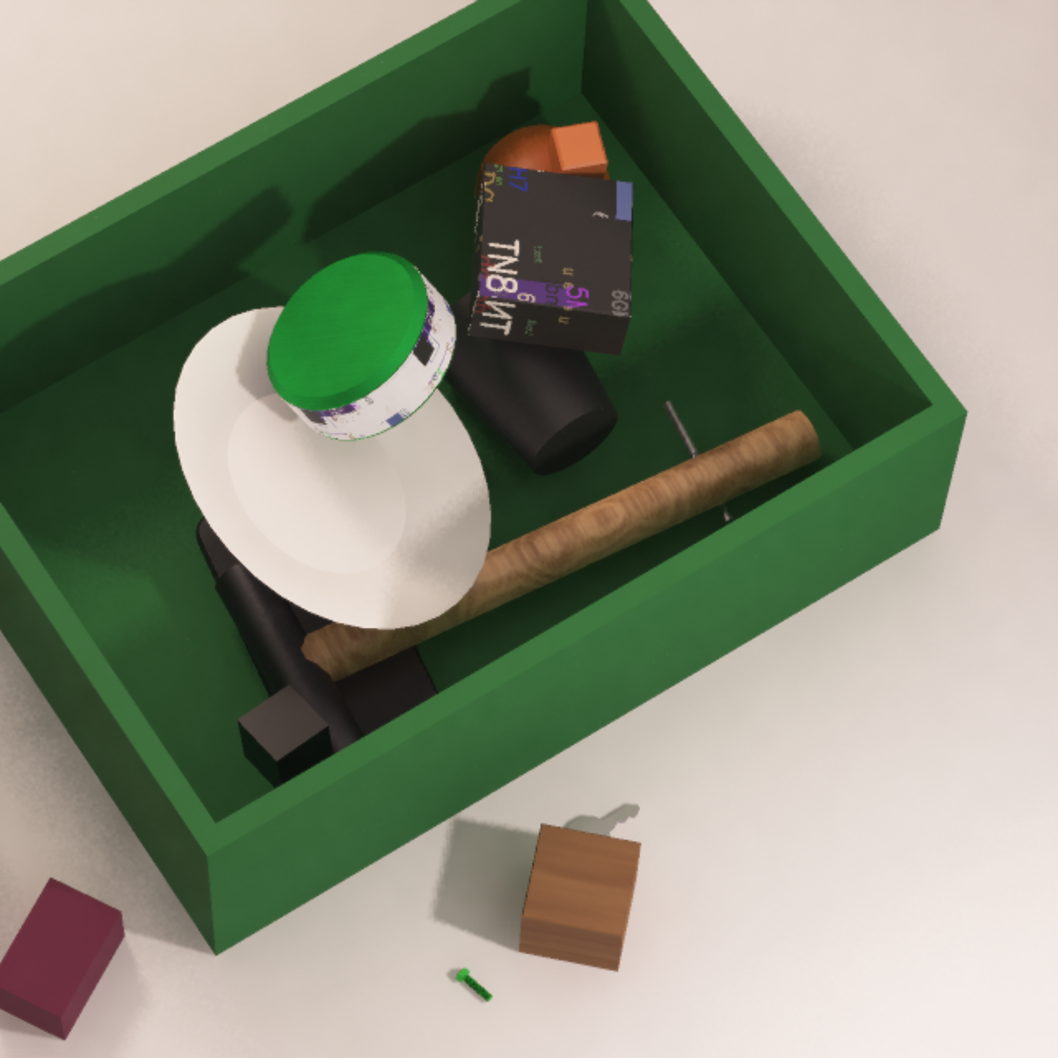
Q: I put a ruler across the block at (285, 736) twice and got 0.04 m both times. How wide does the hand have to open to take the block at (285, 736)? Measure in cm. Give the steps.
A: Actual span ≈ 4.0 cm (from the question)
There's nothing to calculate: the width is 4.0 cm.
